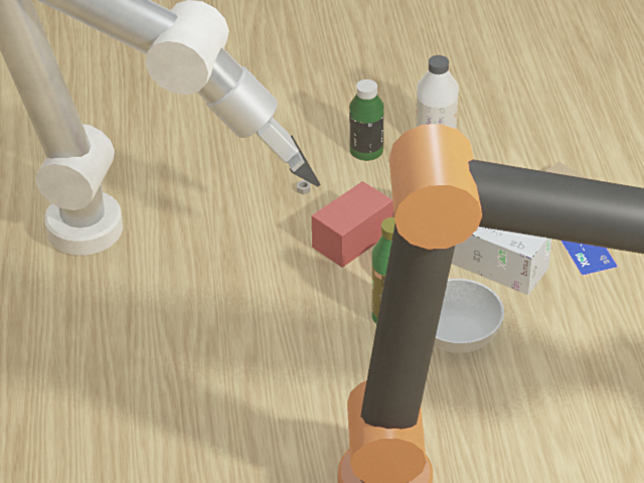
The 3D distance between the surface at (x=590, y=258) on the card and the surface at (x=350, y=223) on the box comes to 0.34 metres.
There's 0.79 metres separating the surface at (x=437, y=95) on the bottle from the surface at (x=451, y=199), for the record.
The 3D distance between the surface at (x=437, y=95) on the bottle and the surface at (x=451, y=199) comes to 0.79 metres.
